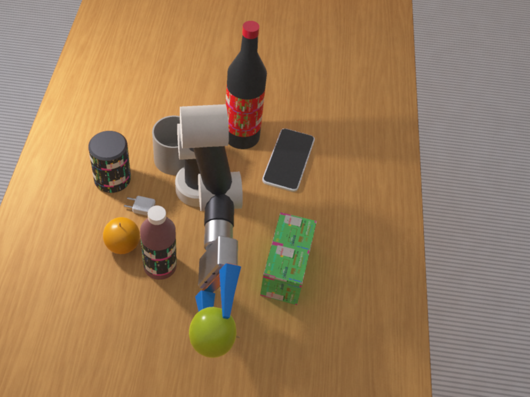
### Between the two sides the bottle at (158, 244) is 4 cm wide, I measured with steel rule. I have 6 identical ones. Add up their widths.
24 cm

